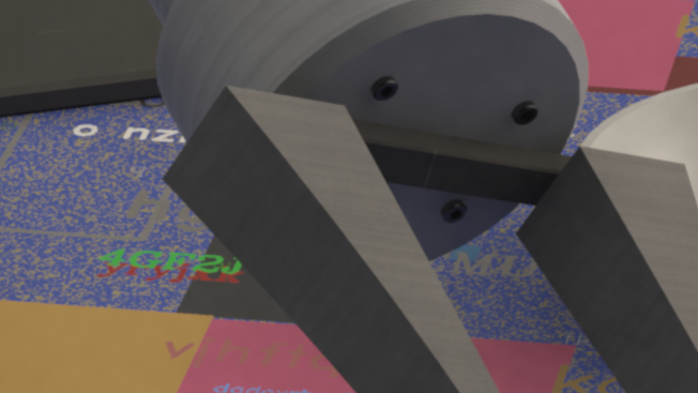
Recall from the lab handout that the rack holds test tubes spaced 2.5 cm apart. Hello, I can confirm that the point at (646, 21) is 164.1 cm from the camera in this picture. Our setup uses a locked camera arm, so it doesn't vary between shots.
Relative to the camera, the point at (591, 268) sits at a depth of 93.7 cm.
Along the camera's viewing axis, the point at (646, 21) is 164.1 cm out.
